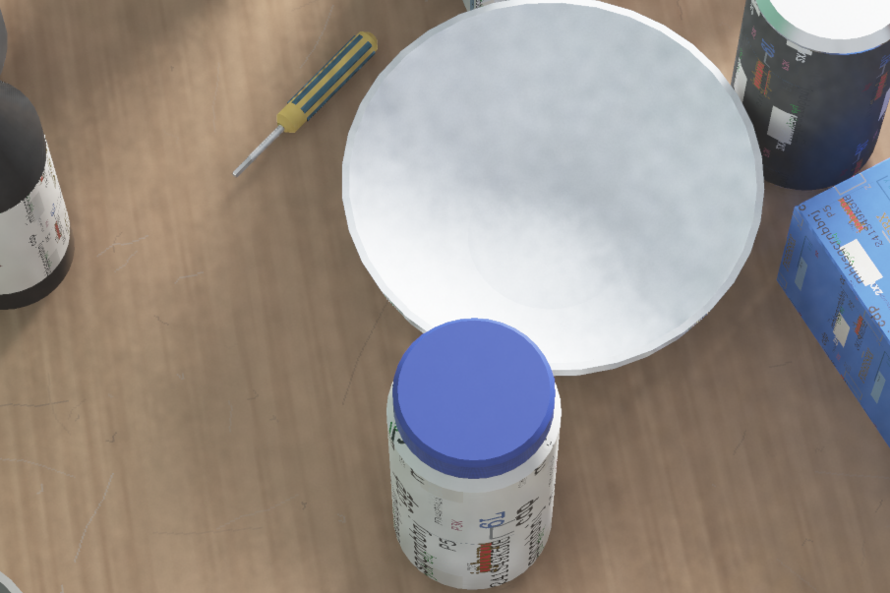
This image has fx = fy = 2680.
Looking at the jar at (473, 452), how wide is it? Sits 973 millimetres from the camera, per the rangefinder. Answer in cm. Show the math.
Depth ≈ 97.3 cm, as given
Edges: (389, 446), (555, 460)
Size in pixels = √((555 - 389)² + (460 - 446)²) = 167 px
True size = depth × size in pixels / focal length = 97.3 × 167 / 2680 = 6.1 cm
